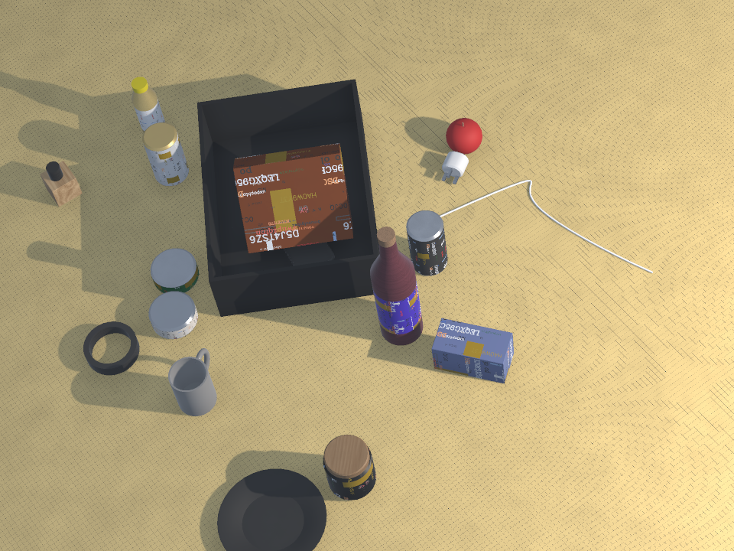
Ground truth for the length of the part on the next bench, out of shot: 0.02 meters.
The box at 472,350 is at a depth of 3 meters.
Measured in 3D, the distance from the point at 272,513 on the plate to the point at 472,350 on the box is 0.4 meters.
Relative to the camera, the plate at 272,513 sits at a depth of 3 meters.
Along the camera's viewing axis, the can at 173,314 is 3.2 meters out.
